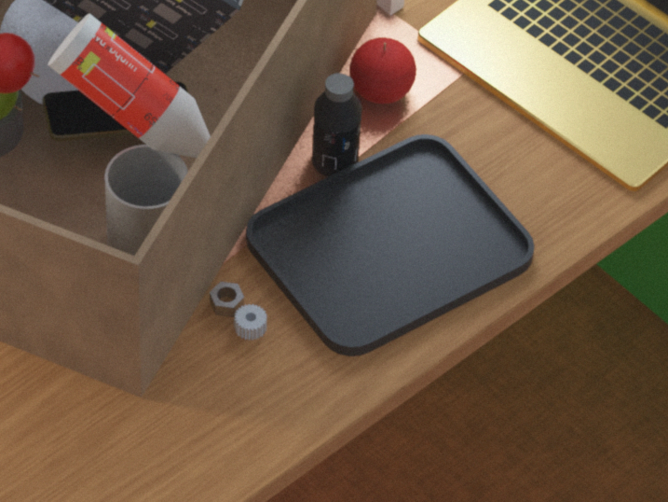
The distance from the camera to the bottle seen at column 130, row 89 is 3.1 m.
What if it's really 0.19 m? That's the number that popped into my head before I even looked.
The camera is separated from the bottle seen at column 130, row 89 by 3.1 m.
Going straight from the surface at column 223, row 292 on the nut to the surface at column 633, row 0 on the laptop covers 0.63 m.
